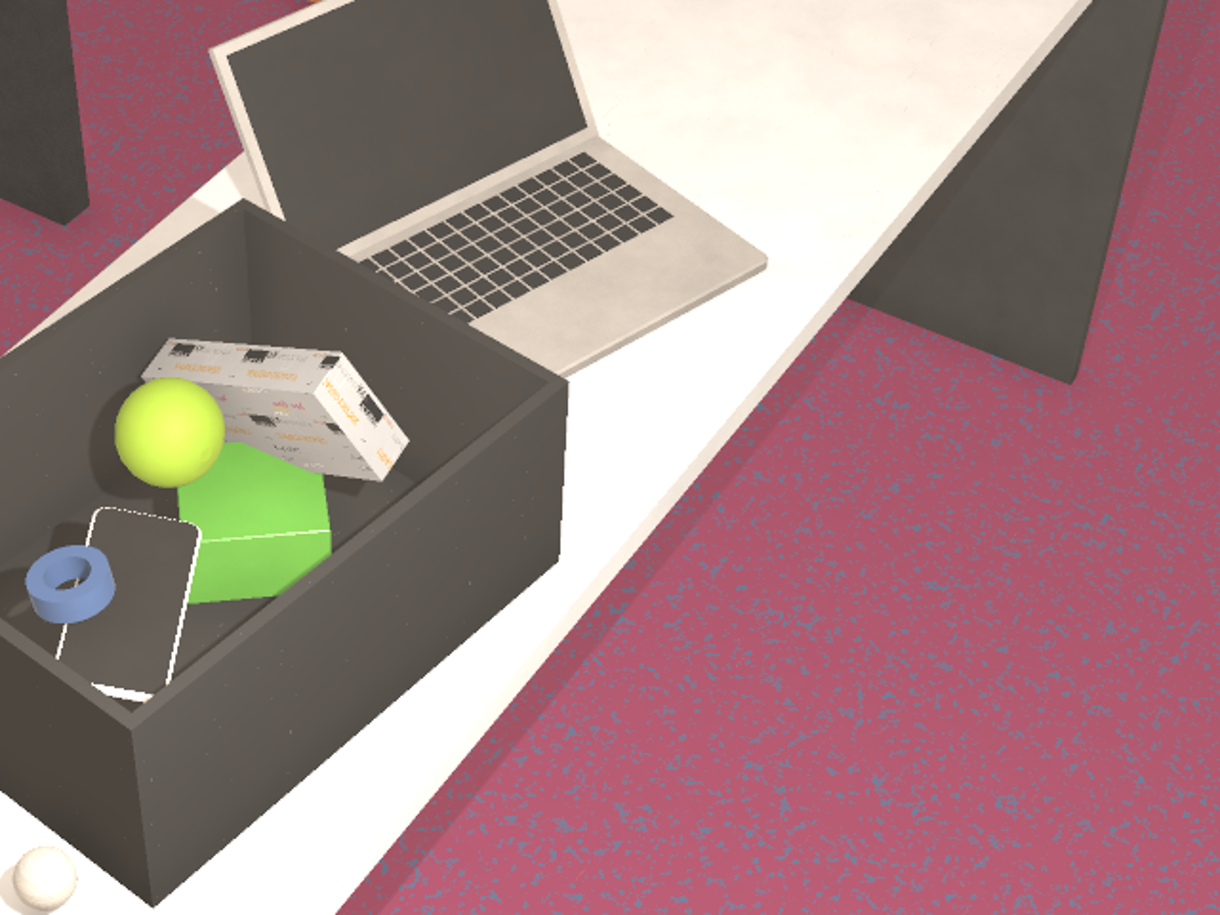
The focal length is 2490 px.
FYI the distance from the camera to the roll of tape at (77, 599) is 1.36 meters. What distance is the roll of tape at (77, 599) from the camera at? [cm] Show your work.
Depth = 136.0 cm (as stated)
So the depth is 136.0 cm.
